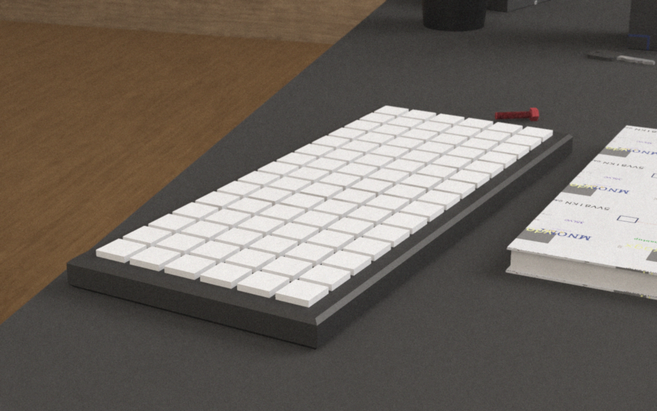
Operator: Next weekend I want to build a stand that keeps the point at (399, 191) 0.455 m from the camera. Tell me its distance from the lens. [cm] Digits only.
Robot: 63.4
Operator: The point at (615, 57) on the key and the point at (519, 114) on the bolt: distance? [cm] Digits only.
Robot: 19.9
